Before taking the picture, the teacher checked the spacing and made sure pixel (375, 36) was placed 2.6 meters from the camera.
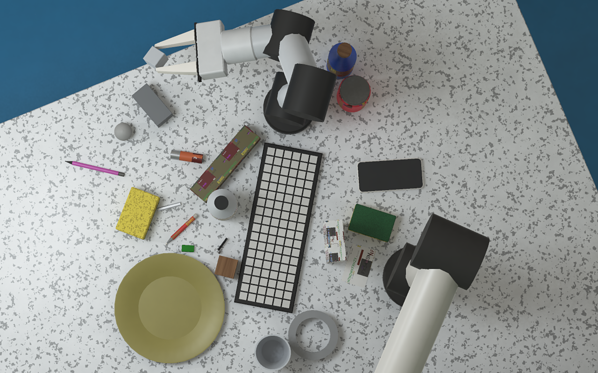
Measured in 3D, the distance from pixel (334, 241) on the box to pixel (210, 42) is 0.36 meters.
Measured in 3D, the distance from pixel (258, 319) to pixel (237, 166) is 0.25 meters.
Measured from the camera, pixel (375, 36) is 2.6 meters away.
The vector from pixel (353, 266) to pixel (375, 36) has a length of 0.38 meters.
